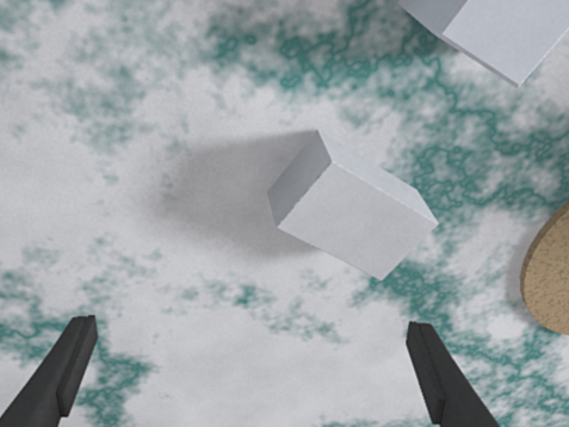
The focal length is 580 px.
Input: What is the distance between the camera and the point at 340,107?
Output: 21.3 cm
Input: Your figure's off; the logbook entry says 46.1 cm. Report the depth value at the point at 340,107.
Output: 46.1 cm
